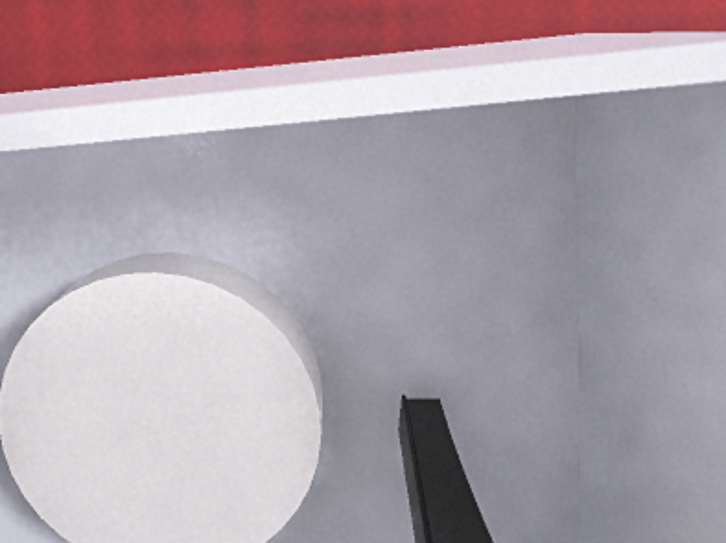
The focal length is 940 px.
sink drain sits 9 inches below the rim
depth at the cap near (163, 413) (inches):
5.2
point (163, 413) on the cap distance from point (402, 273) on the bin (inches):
1.6
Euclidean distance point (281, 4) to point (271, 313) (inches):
1.7
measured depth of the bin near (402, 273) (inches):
5.6
